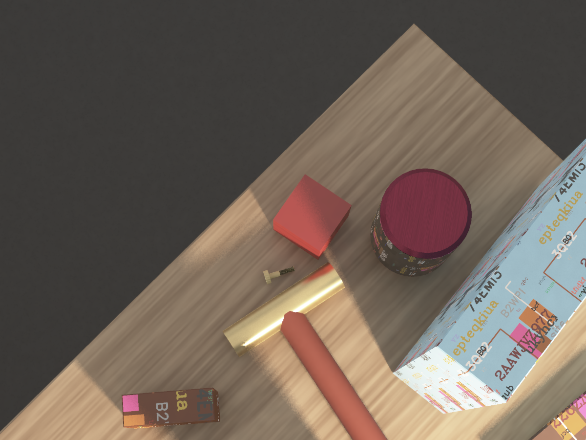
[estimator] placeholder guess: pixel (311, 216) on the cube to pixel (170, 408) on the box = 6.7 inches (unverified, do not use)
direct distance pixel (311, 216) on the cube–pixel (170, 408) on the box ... 7.9 inches
